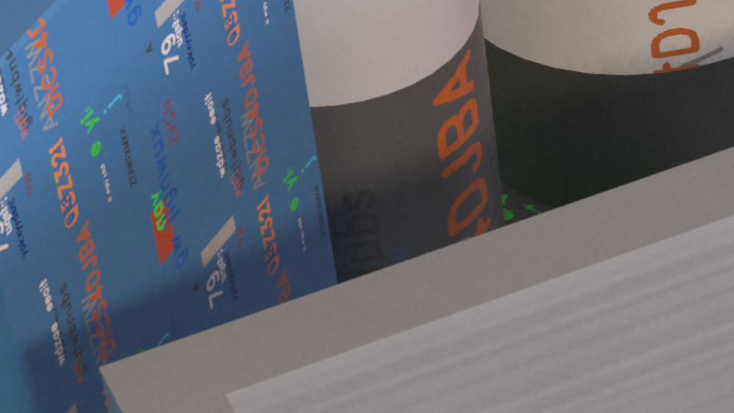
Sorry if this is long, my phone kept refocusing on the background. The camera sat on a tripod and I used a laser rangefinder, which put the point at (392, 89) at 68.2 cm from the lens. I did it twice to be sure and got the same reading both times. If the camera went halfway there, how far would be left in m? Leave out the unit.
0.341
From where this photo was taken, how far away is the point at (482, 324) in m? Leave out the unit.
0.496
